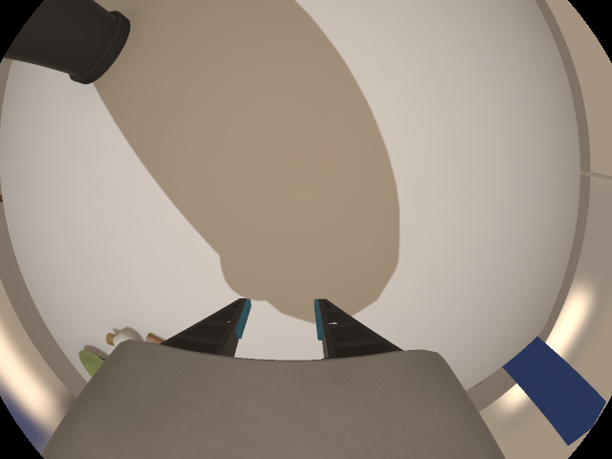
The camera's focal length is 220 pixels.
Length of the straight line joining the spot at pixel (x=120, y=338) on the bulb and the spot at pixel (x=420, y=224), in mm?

354 millimetres or so.

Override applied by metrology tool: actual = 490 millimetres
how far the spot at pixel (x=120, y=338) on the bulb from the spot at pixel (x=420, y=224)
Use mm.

Straight line: 490 millimetres.

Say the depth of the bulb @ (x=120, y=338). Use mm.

The camera is 231 millimetres from the bulb @ (x=120, y=338).

